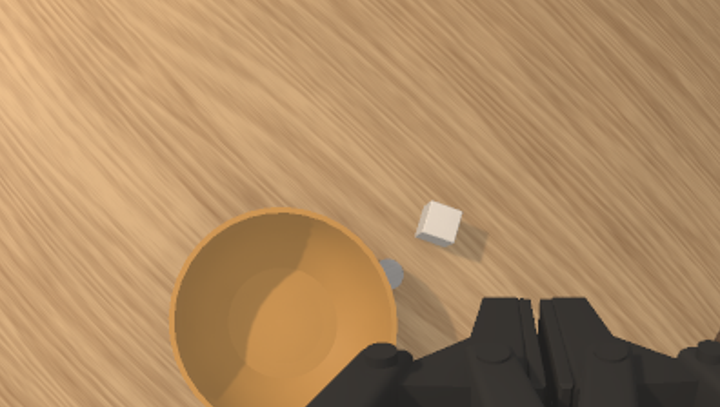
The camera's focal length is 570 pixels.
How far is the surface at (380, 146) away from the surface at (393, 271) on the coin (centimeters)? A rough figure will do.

~8 cm.

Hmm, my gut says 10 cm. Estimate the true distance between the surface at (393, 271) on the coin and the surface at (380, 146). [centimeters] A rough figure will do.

~8 cm.

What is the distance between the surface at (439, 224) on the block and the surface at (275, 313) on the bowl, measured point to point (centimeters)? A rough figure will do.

~11 cm.

